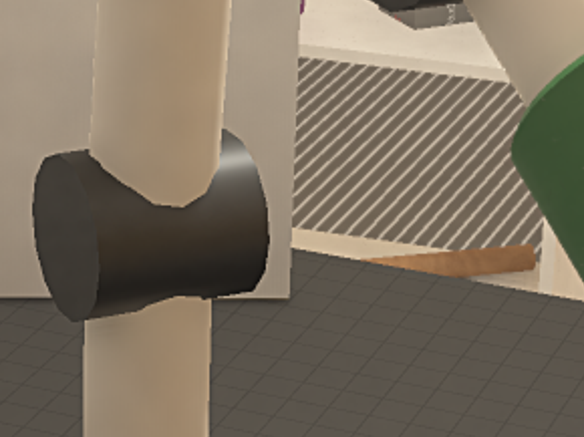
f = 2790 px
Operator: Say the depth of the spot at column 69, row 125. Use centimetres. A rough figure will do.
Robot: 137 cm.
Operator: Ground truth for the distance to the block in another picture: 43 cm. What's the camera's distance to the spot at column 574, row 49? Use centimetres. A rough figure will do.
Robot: 69 cm.
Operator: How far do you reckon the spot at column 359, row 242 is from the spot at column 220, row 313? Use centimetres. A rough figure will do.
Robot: 122 cm.
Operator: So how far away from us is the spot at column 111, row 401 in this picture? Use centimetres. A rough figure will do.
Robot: 105 cm.
